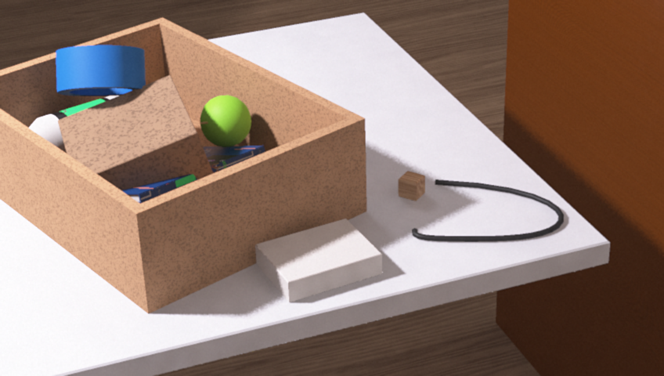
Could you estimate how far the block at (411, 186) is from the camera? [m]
1.53

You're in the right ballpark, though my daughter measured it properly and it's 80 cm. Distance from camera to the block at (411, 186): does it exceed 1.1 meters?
no

